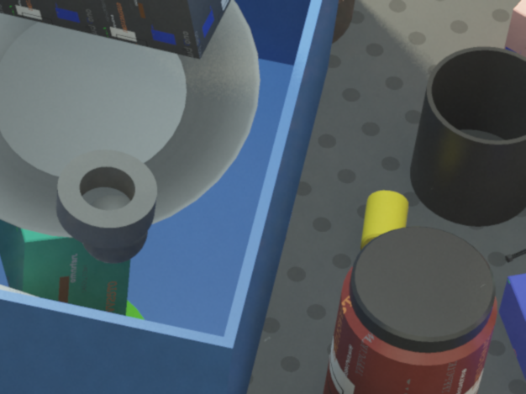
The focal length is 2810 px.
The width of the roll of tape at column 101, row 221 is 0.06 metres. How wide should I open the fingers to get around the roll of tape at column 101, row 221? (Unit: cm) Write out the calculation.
Actual size = 6.0 cm (your figure)
Answer: 6.0 cm
